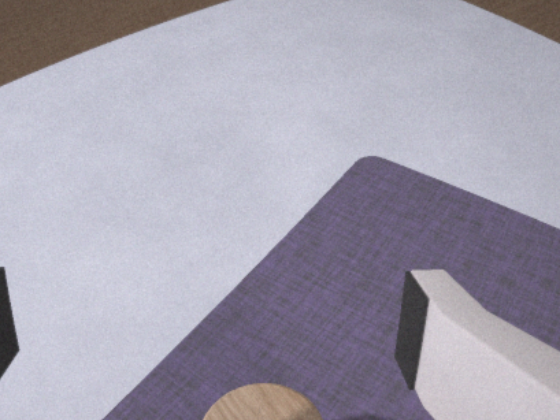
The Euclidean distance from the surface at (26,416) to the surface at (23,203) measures 17.8 centimeters.
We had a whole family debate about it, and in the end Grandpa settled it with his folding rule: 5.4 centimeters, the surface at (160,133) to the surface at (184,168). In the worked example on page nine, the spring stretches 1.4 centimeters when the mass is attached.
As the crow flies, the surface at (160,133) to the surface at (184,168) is 5.4 centimeters.
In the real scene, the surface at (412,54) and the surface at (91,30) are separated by 243.9 centimeters, point to point.
